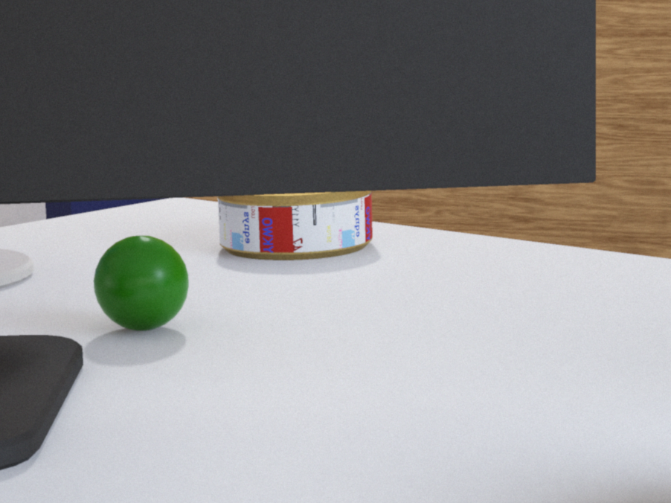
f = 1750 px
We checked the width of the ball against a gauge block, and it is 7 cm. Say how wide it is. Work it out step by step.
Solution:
True size = 7.0 cm (your figure)
There's nothing to calculate: the width is 7.0 cm.
